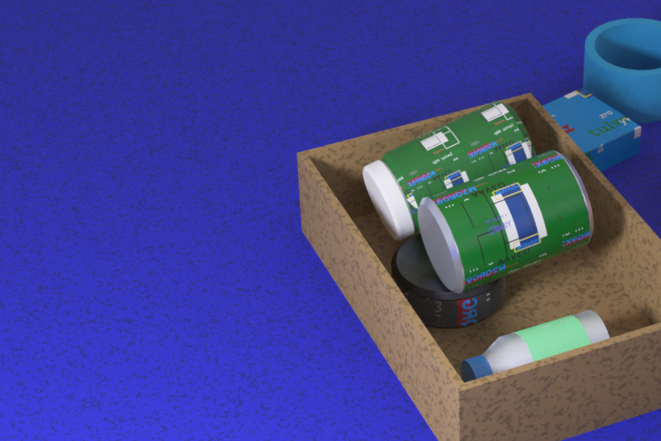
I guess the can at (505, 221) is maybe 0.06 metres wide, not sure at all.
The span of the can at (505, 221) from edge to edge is 0.07 metres.
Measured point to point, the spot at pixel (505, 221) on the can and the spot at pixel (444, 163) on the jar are 0.1 metres apart.
